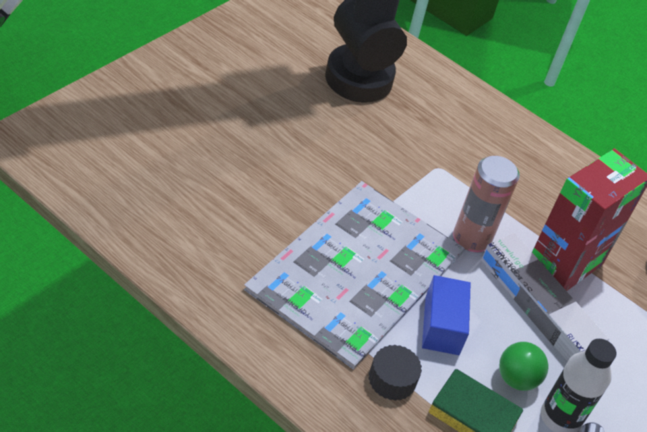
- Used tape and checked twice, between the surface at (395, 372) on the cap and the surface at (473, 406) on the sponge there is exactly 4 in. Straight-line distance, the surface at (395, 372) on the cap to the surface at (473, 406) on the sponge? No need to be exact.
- 4 in.
